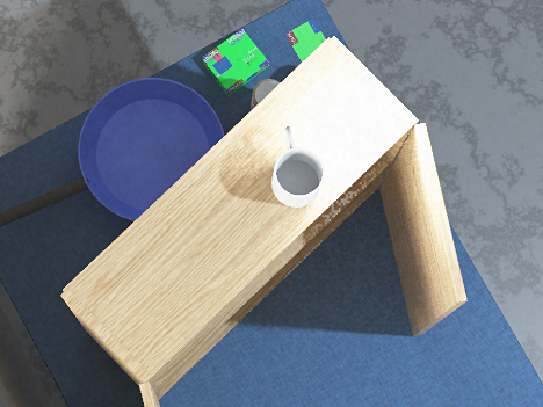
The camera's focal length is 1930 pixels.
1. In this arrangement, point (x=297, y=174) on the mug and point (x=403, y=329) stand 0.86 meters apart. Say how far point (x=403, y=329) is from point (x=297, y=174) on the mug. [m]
0.86 meters.
